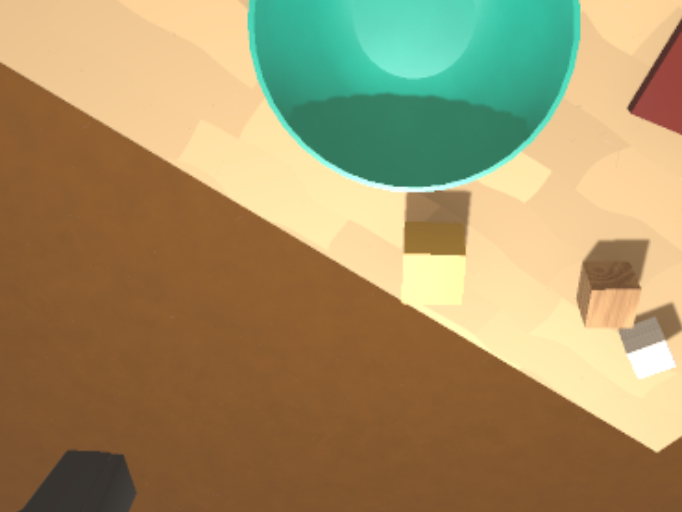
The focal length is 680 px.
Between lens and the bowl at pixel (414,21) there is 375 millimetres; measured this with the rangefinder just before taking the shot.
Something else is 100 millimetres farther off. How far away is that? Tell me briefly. Going by the figure you gave, it's 475 millimetres.
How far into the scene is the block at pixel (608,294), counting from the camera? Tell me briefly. Measured from the camera, the block at pixel (608,294) is 427 millimetres away.
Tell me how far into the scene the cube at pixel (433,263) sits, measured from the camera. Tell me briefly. Seen from the camera, the cube at pixel (433,263) lies at a depth of 419 millimetres.
